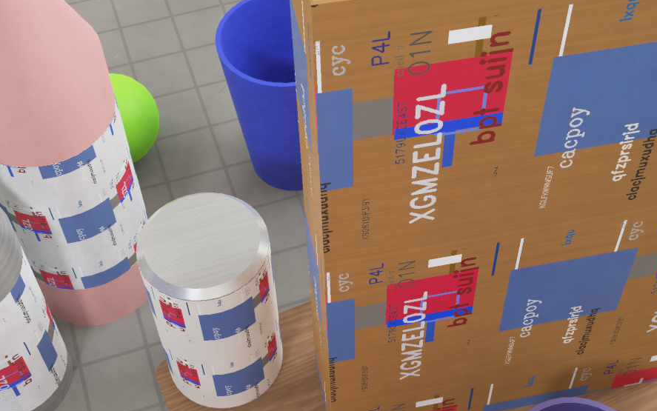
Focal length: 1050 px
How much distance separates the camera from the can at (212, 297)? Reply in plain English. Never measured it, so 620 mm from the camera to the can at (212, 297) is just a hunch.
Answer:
The can at (212, 297) sits 505 mm from the camera.
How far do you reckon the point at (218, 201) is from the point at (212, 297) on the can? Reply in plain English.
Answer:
A string stretched from the point at (212, 297) on the can to the point at (218, 201) would measure 56 mm.
